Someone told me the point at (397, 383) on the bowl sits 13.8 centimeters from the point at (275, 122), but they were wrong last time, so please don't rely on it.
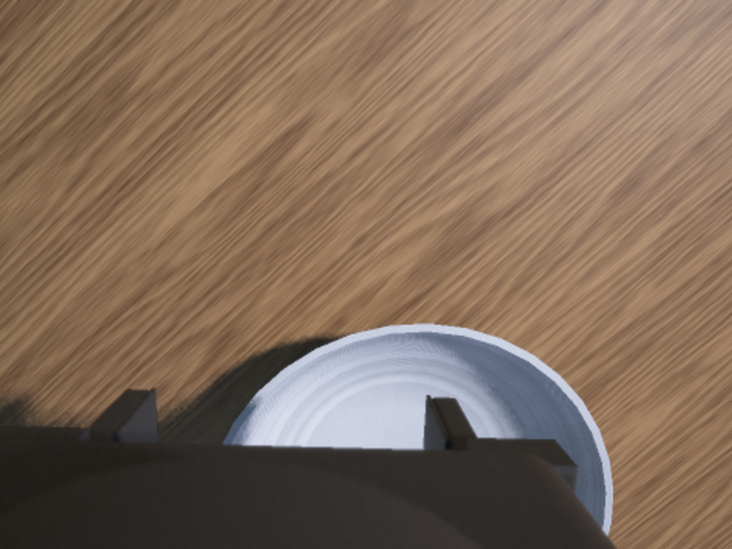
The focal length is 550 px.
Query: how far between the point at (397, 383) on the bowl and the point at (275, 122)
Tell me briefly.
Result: 12.1 centimeters
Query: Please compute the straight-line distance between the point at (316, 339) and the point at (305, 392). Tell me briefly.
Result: Estimated: 2.4 centimeters.
